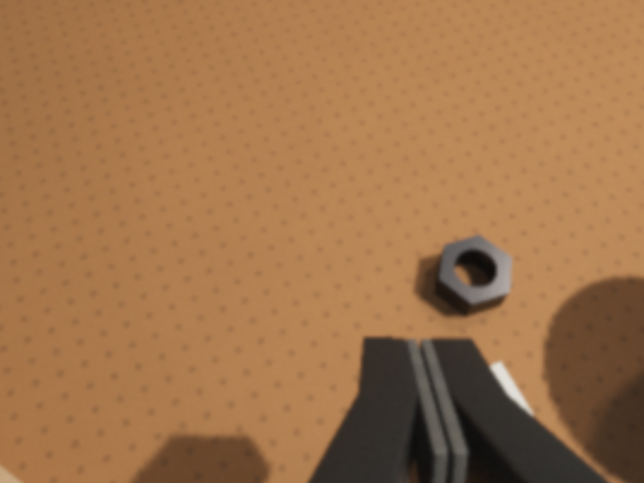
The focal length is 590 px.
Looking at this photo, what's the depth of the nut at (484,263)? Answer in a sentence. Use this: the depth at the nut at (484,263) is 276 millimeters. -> The camera sees the nut at (484,263) at a depth of 276 millimeters.
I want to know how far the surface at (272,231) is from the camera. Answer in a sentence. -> The camera is separated from the surface at (272,231) by 293 millimeters.
